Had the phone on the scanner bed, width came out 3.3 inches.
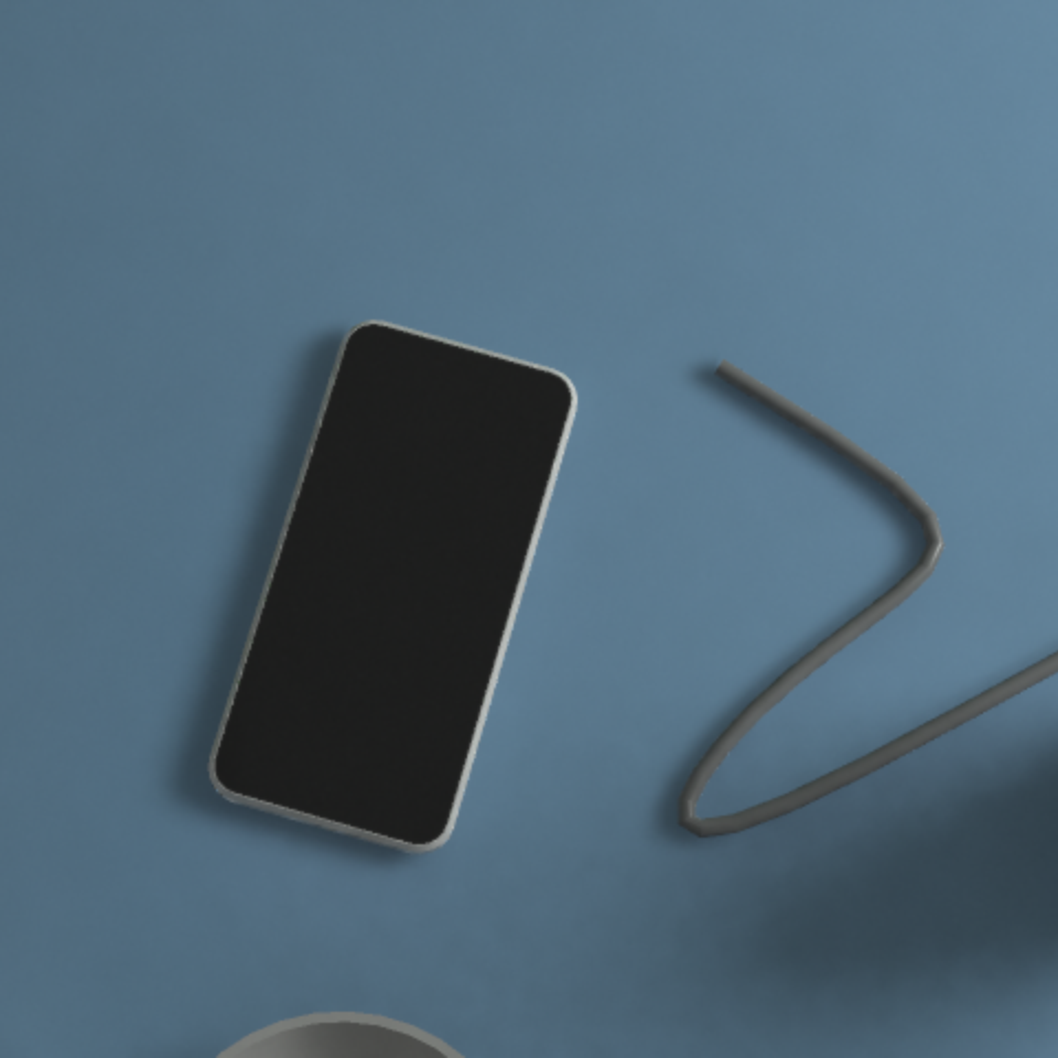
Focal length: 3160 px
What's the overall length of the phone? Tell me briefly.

It's 6.9 inches long.

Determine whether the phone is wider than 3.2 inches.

Yes

